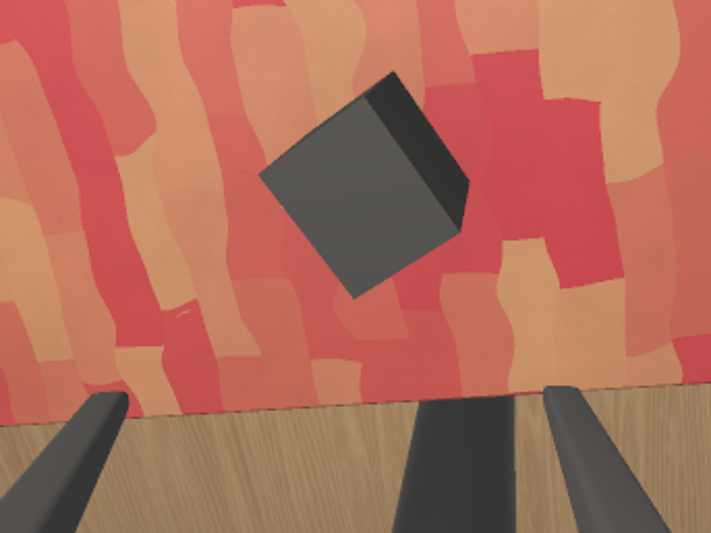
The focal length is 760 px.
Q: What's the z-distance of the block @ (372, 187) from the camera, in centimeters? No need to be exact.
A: 24 cm
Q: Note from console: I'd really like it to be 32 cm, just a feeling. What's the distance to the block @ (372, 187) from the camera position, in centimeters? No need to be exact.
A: 24 cm
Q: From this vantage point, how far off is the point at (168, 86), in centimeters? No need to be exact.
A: 30 cm
